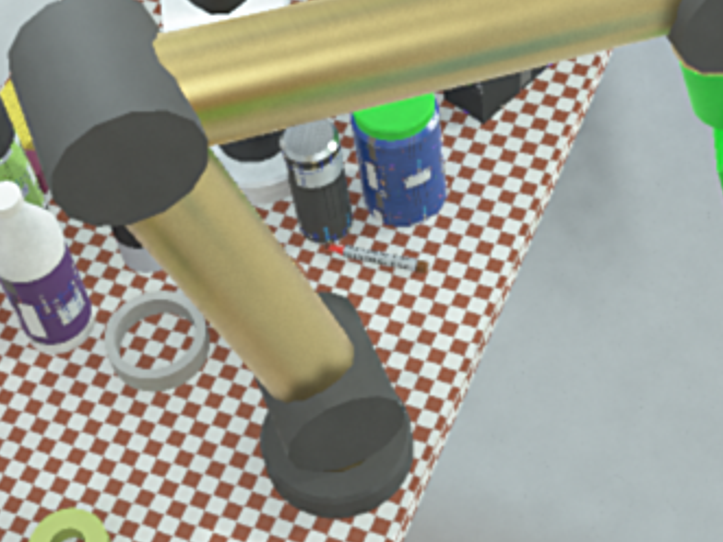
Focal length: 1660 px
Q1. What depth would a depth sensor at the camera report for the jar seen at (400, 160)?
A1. Approx. 149.1 centimetres.

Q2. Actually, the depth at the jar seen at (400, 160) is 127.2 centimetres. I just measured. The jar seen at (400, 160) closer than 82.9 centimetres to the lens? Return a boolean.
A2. False

